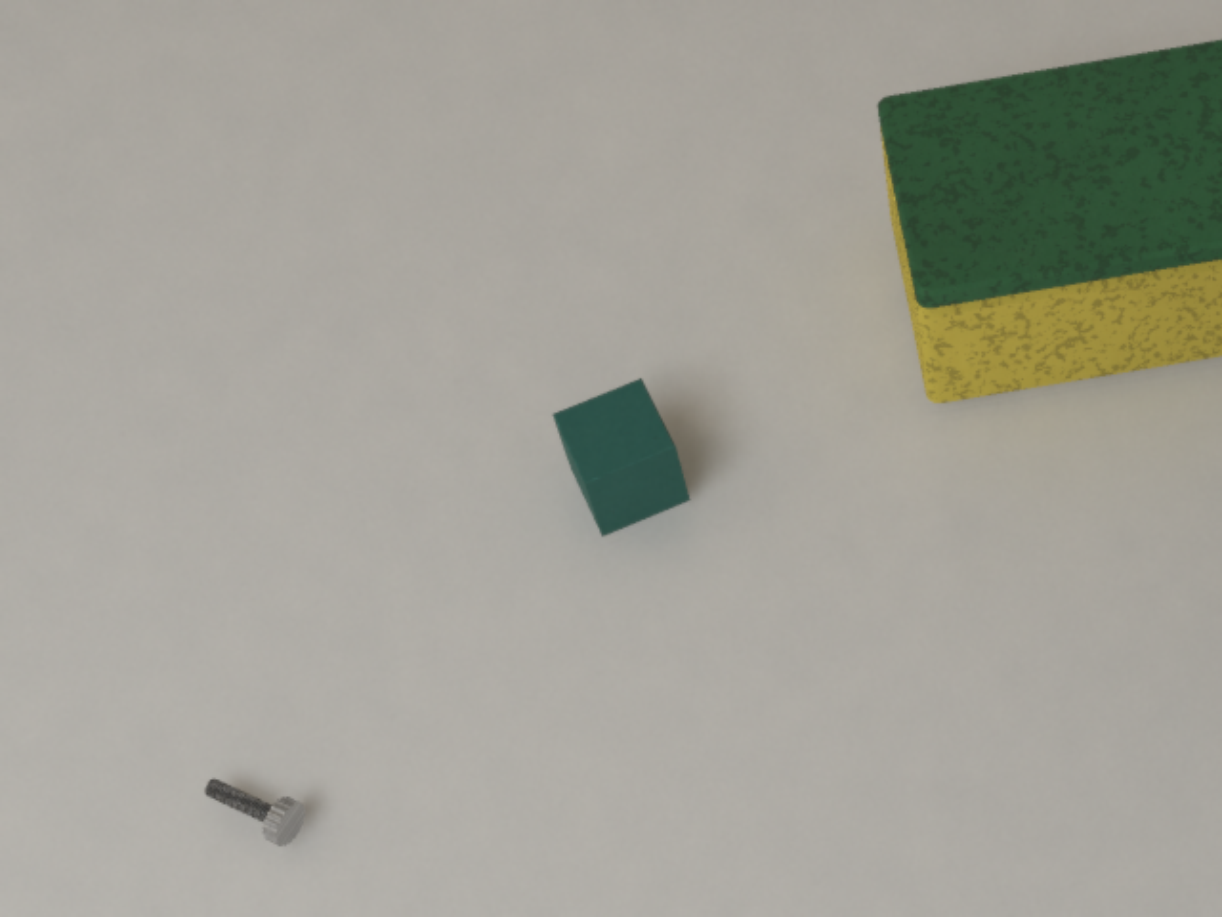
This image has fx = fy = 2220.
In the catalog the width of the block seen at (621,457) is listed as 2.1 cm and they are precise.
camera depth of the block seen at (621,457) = 46.2 cm
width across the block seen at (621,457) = 2.1 cm
